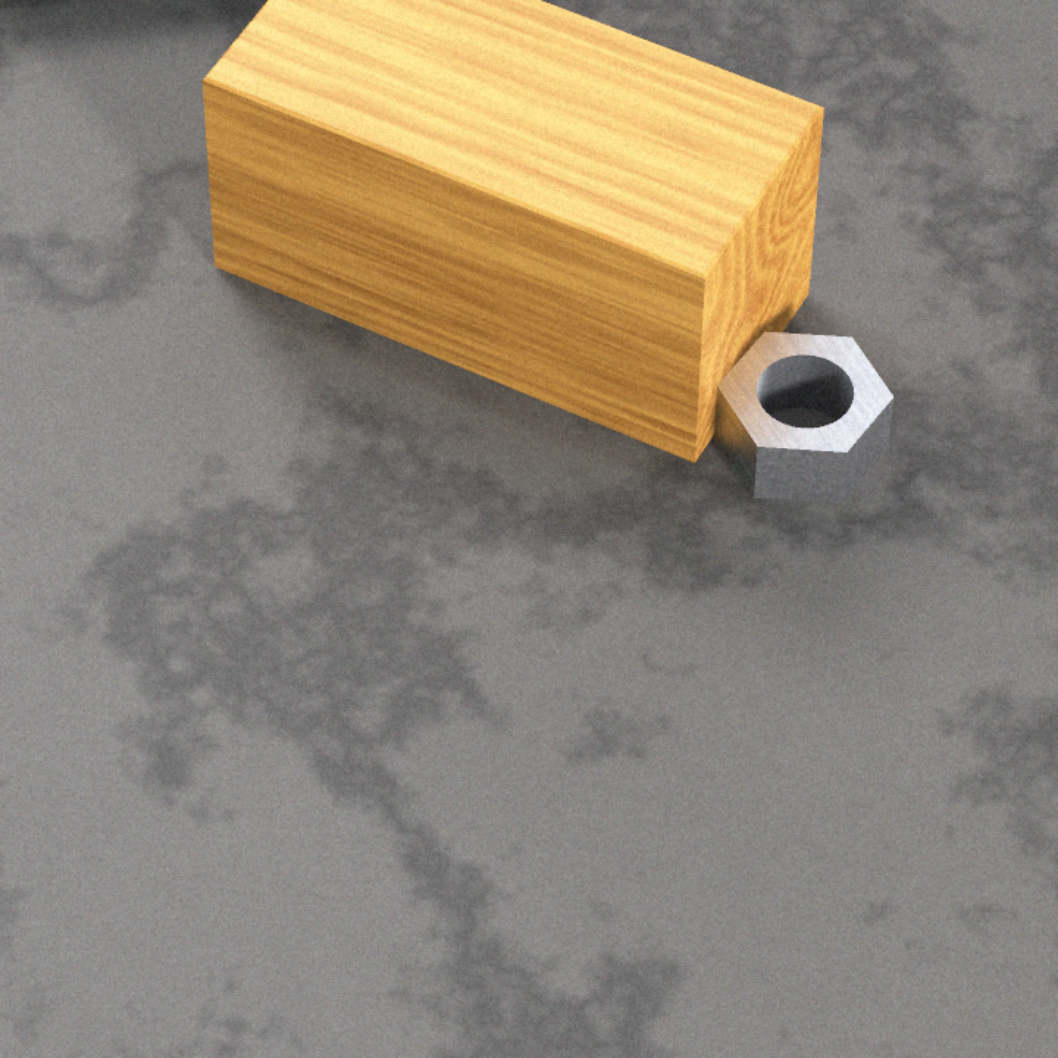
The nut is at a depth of 77.2 cm.
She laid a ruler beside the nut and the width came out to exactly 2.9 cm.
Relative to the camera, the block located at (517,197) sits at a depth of 74.5 cm.
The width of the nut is 2.9 cm.
